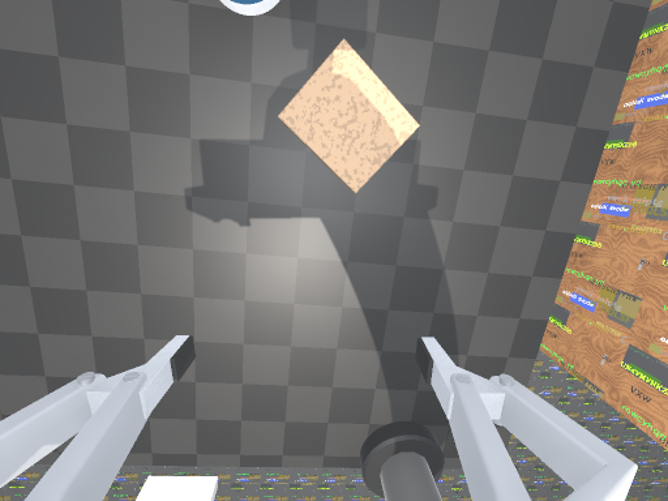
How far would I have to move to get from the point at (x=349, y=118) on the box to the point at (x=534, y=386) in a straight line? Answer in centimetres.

184.5

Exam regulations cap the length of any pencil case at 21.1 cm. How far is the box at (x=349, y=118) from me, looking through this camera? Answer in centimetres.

21.3

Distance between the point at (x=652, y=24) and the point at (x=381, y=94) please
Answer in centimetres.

61.6

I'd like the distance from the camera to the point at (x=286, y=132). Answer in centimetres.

23.3

